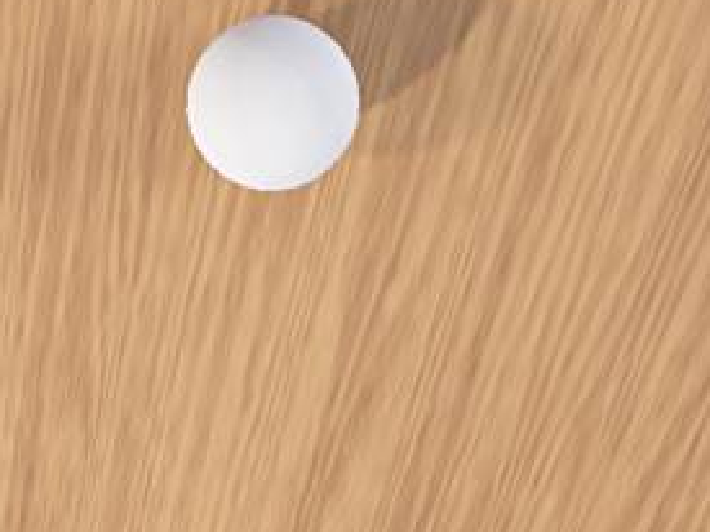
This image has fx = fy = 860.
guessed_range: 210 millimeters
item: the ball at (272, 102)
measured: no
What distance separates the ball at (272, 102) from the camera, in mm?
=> 183 millimetres
